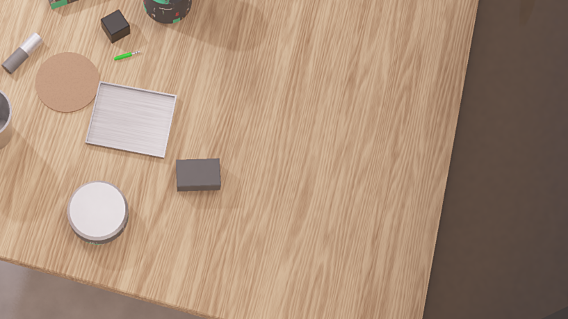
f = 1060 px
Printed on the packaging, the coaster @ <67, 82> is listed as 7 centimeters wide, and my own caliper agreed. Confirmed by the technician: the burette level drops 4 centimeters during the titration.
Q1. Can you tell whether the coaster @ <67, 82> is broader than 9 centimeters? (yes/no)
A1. no

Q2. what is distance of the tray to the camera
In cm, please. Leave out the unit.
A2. 115

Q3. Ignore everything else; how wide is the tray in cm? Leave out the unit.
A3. 9

